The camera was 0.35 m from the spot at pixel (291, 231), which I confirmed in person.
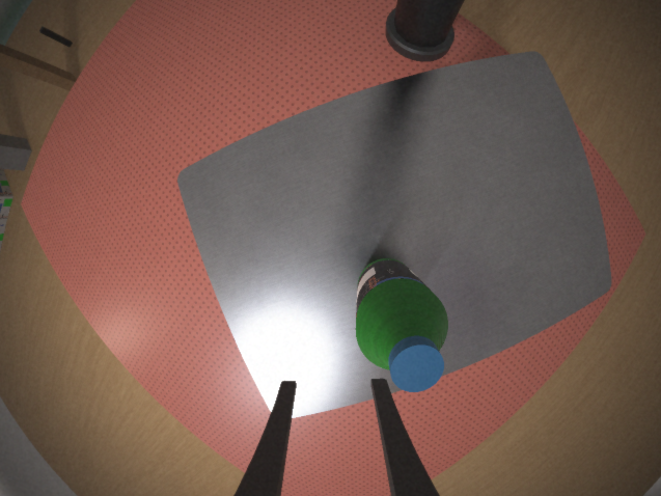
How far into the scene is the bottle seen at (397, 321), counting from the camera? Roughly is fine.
That's 0.18 m.

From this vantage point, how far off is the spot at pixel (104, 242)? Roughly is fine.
The depth is 0.38 m.

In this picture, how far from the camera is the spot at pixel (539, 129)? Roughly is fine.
0.31 m from the camera.

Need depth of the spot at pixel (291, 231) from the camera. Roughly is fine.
That's given as 0.35 m.

